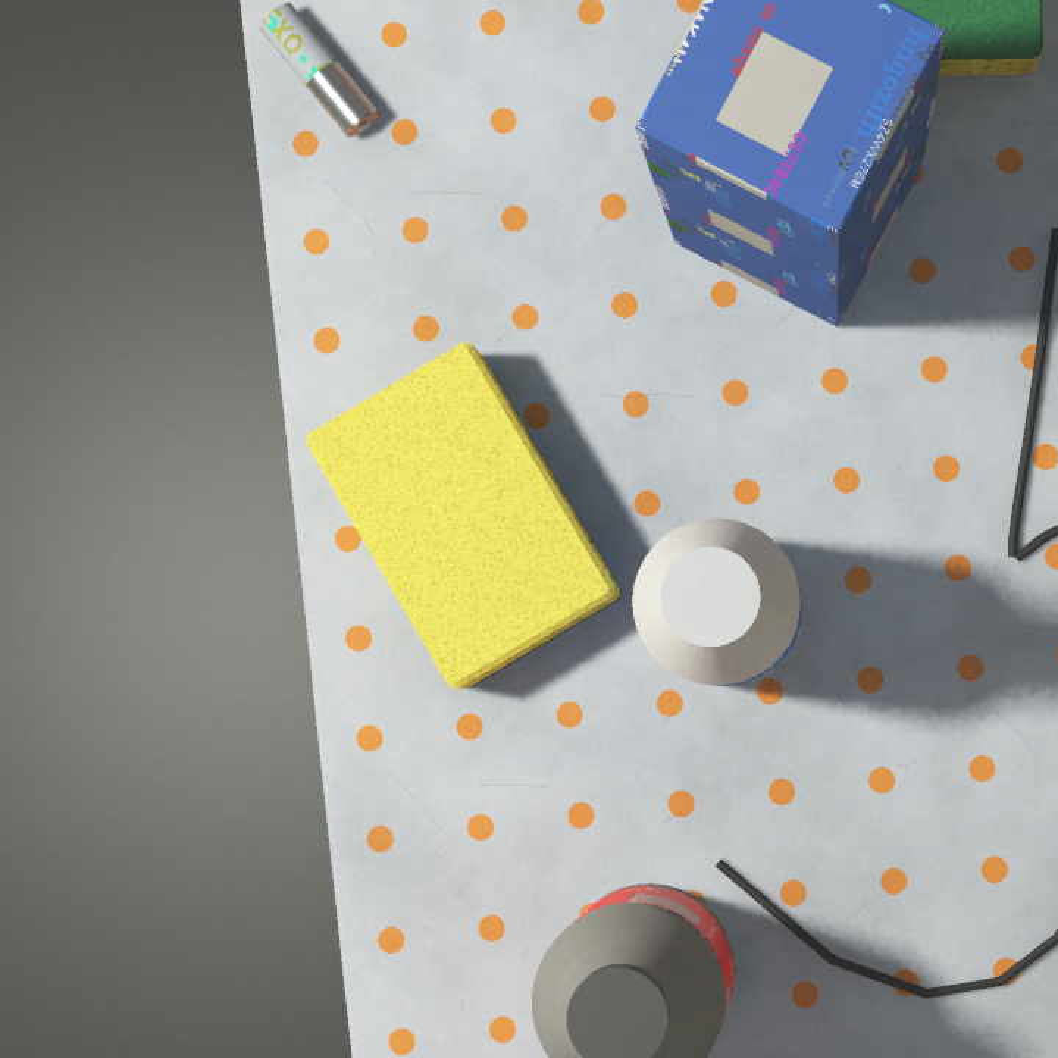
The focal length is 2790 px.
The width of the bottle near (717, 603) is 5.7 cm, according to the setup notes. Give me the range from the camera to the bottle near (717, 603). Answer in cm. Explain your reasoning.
Real span = 5.7 cm (from the question)
Opposite edges: (637, 623), (796, 583)
Span in the image = sqrt((796 - 637)**2 + (623 - 583)**2) = 164 px
Depth = focal length * real span / span in the image = 2790 * 5.7 / 164 = 97.0 cm
